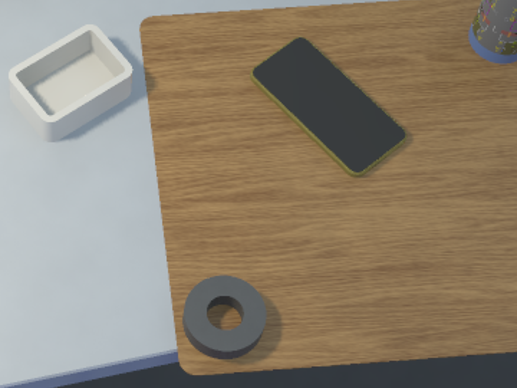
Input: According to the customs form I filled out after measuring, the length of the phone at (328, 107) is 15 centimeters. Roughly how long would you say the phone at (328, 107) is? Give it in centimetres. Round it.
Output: 15 centimeters
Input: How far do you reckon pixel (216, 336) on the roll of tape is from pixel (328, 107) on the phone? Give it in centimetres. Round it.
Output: 27 centimeters
